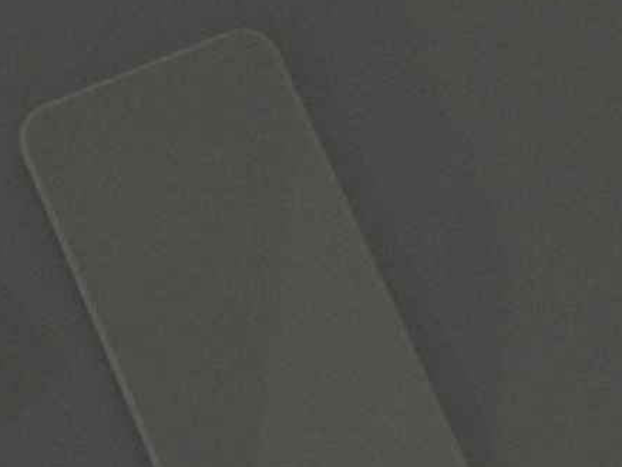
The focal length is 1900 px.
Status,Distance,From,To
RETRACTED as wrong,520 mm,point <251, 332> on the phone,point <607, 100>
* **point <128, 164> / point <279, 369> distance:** 71 mm
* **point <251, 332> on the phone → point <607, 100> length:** 121 mm
